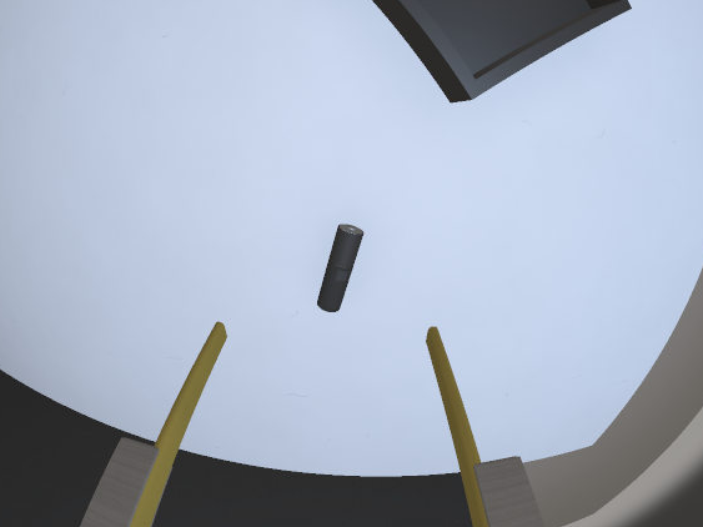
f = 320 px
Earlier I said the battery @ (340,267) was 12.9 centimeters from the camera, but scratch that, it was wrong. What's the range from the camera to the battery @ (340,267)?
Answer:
16.9 centimeters
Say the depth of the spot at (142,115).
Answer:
14.2 centimeters
